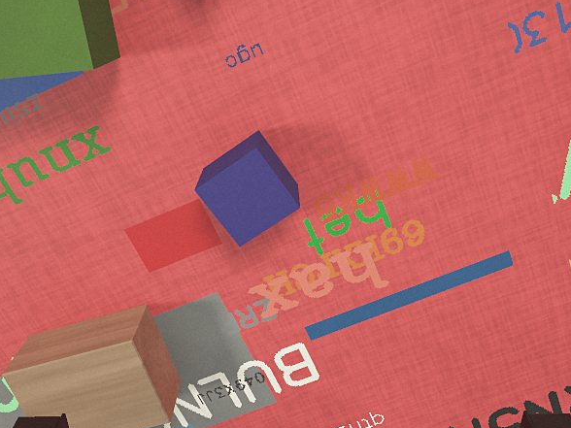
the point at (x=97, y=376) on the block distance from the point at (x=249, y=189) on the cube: 11.4 centimetres
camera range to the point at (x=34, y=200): 26.9 centimetres
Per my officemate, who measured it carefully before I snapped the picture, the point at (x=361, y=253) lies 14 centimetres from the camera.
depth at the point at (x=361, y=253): 14 centimetres
